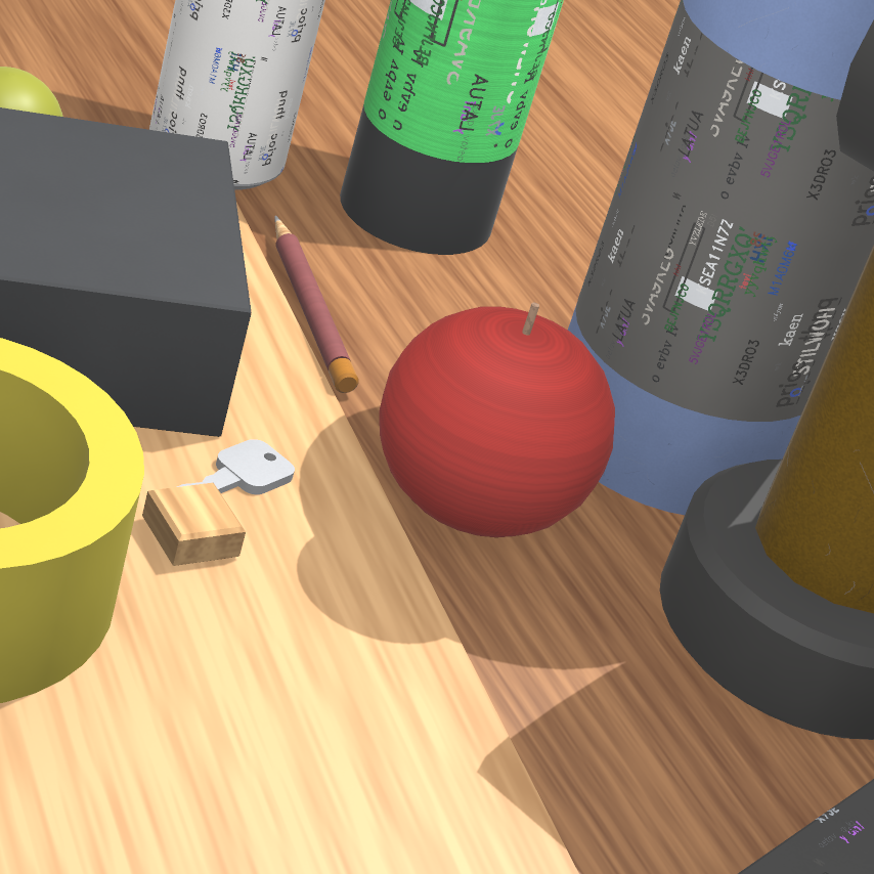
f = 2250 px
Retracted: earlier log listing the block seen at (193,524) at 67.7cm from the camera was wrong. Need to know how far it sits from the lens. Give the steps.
Real size ≈ 2.5 cm
Opposite edges: (150, 529), (235, 517)
Size in pixels = √((235 − 150)² + (529 − 517)²) = 86 px
Distance from the camera = focal length × real size / size in pixels = 2250 × 2.5 / 86 = 65.4 cm
